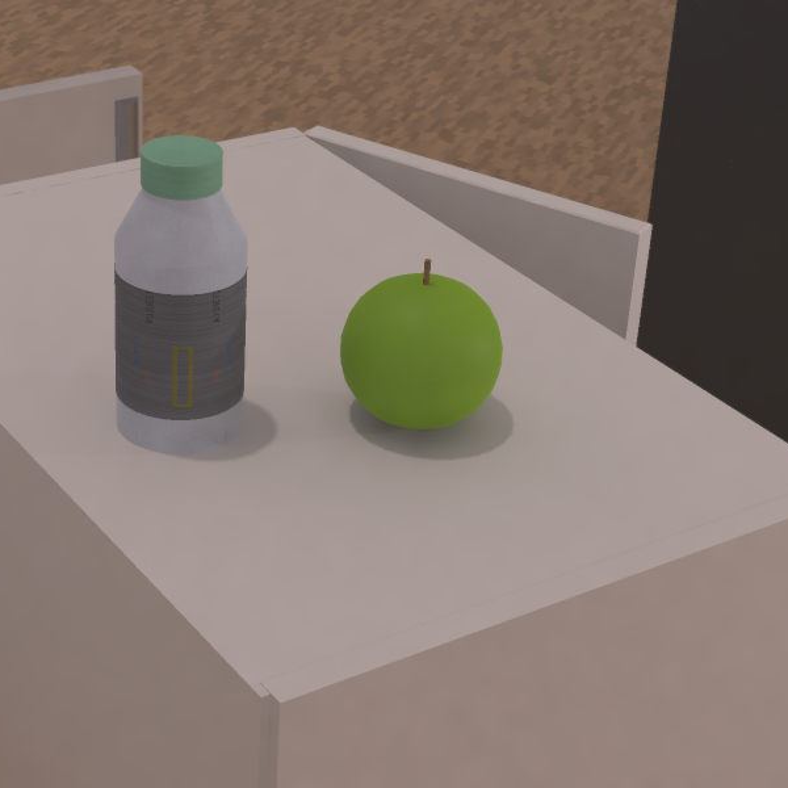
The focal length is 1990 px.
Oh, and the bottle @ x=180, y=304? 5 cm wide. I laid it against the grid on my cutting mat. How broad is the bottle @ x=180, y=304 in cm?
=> 5 cm
